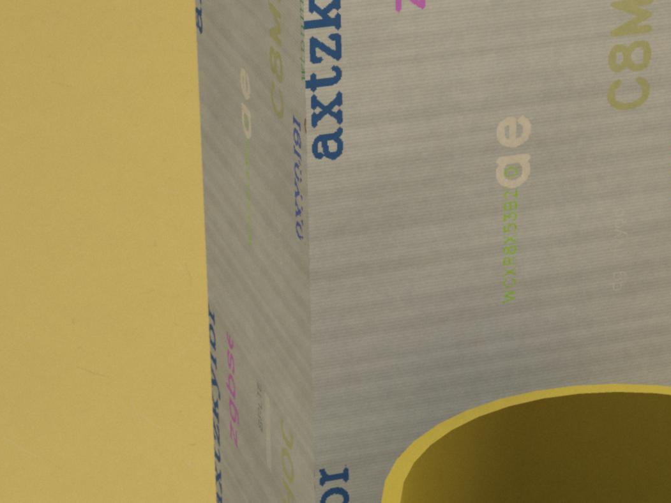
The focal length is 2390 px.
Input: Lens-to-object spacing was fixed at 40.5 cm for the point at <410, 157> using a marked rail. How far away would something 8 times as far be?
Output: 324 cm
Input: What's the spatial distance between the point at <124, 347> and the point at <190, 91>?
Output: 20.5 cm
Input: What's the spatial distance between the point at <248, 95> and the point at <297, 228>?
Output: 3.3 cm
